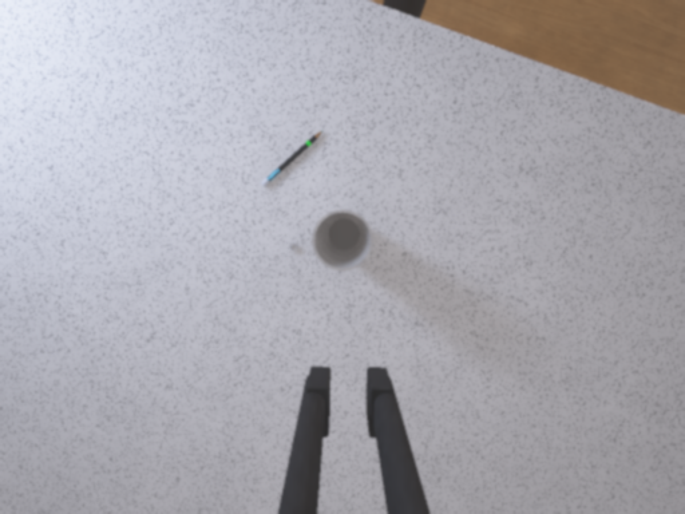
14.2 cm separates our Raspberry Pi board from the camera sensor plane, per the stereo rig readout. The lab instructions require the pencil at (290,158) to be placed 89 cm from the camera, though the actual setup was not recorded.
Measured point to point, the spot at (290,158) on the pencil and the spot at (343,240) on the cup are 12.6 cm apart.
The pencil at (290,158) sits 48.8 cm from the camera.
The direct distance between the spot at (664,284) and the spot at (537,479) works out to 32.7 cm.
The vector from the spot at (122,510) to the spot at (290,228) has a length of 50.5 cm.
